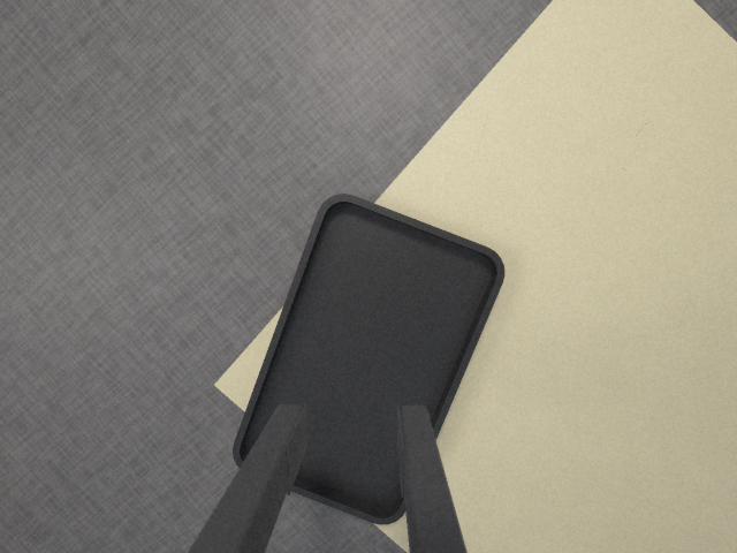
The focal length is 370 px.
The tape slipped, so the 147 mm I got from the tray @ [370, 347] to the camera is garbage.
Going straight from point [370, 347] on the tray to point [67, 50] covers 235 mm.
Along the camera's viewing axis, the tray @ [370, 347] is 208 mm out.
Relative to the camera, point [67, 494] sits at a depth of 228 mm.
